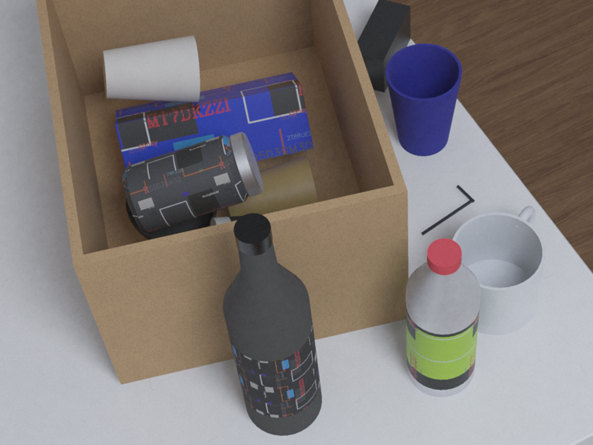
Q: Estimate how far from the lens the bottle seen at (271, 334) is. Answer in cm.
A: approximately 109.8 cm
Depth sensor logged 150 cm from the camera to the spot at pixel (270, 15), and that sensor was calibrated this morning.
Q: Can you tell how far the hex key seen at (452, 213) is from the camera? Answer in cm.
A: approximately 140.2 cm
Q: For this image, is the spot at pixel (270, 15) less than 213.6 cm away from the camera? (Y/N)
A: Y
